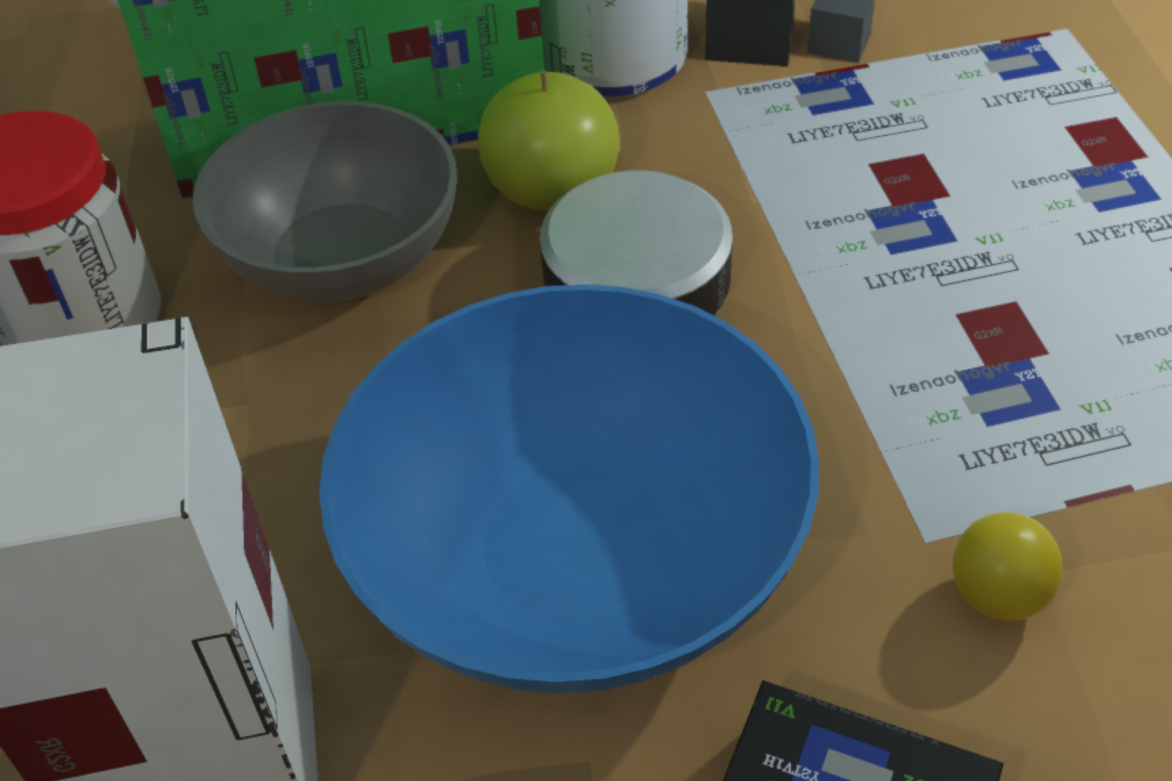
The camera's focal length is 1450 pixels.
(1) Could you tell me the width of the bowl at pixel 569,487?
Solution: 0.177 m
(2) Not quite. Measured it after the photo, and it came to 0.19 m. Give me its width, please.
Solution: 0.19 m
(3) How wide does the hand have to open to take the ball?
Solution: 0.041 m
